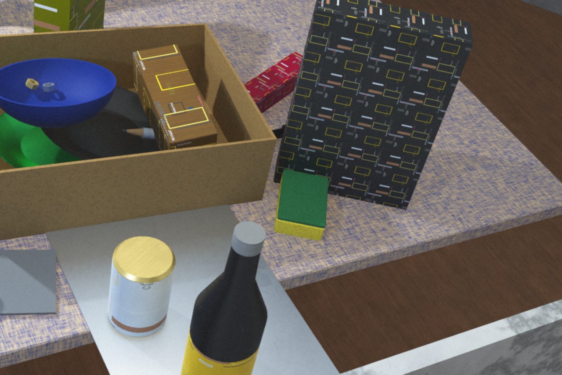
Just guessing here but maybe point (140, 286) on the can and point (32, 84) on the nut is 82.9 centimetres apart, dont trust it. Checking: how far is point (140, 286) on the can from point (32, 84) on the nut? They're about 41 centimetres apart.
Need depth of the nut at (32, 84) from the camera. 122.9 centimetres from the camera.
